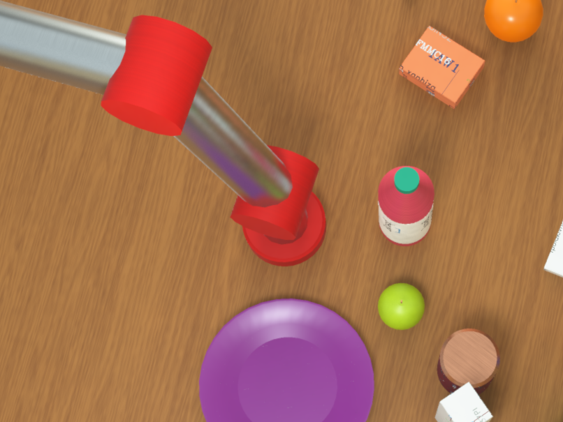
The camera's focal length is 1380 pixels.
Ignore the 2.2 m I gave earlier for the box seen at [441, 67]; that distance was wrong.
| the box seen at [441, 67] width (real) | 0.09 m |
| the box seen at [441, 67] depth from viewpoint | 1.86 m |
